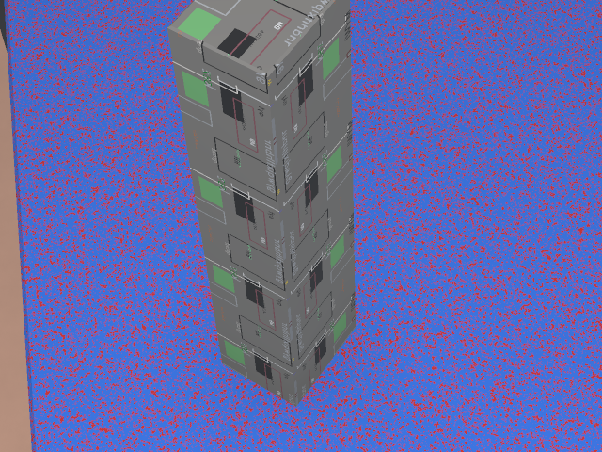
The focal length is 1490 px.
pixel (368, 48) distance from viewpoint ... 70.8 cm
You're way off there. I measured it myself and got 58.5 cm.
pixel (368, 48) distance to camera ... 58.5 cm
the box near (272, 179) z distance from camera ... 39.3 cm
